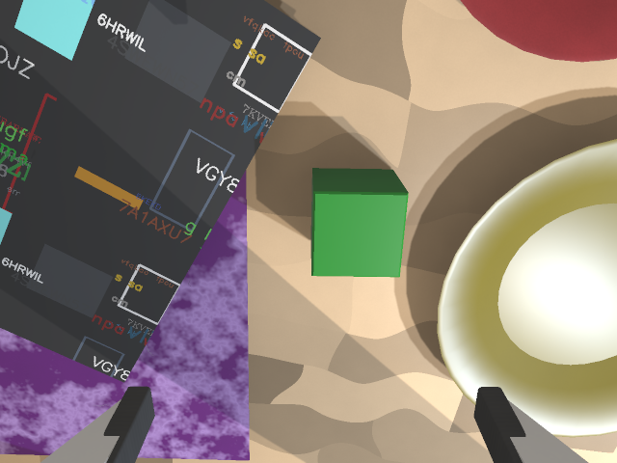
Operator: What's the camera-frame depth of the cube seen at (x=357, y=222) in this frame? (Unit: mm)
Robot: around 212 mm
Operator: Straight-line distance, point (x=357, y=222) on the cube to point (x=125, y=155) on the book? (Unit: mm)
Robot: around 117 mm
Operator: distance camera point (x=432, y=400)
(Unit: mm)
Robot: around 307 mm
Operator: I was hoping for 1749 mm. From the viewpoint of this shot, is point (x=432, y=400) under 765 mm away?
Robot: yes
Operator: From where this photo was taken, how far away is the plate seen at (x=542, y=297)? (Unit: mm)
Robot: around 273 mm
